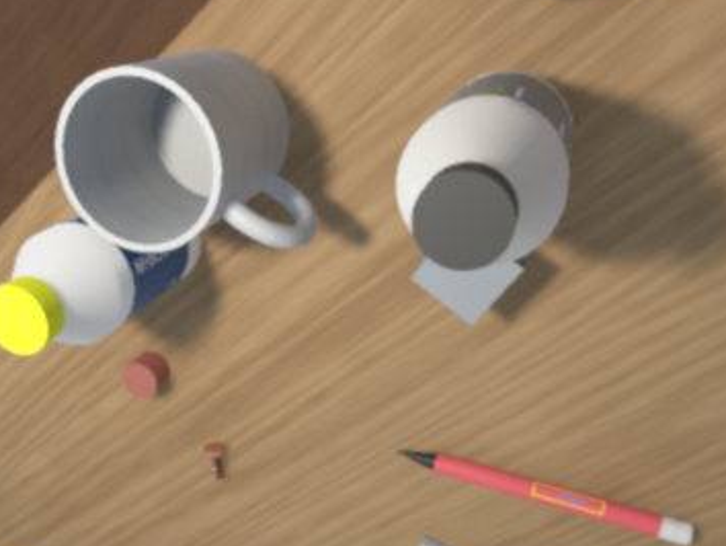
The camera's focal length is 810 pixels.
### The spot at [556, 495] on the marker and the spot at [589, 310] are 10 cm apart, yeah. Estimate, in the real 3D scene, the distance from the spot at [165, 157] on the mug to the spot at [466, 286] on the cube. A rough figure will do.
17 cm

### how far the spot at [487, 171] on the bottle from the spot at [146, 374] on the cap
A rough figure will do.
27 cm

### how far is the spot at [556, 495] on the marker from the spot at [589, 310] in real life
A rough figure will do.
10 cm

